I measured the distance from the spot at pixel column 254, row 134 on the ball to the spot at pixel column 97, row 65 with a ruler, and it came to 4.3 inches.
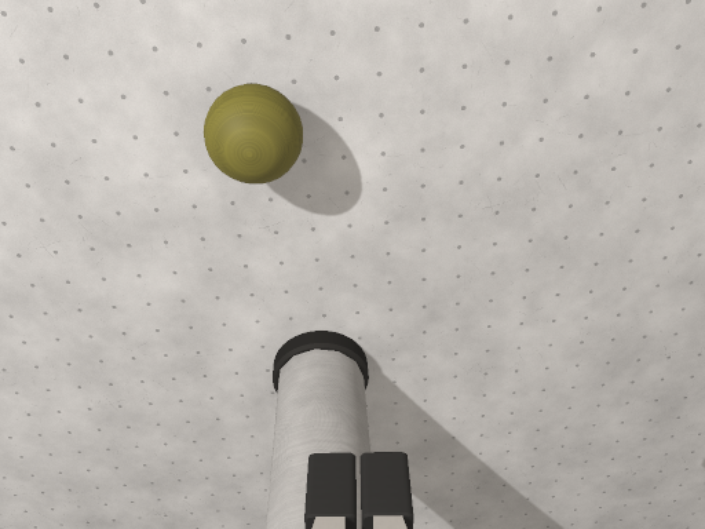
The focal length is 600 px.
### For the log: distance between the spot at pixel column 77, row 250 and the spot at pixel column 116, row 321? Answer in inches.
About 2.5 inches.

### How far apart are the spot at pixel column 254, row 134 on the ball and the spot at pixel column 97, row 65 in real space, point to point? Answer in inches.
4.3 inches.

